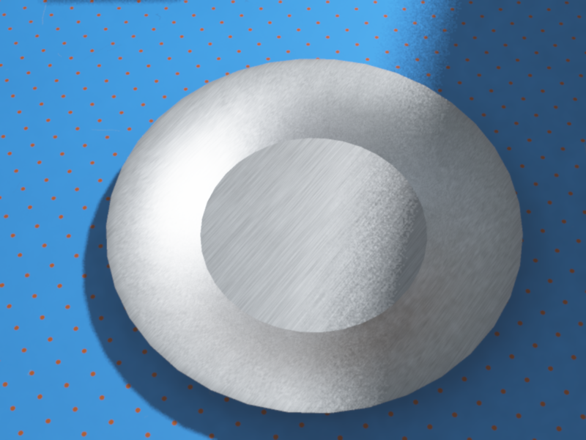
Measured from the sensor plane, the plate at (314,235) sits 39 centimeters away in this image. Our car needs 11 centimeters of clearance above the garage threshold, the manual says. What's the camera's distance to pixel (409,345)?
35.3 centimeters
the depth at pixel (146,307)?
36.1 centimeters
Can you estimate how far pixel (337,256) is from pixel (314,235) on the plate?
1.4 centimeters
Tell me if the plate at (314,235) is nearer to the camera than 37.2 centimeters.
no
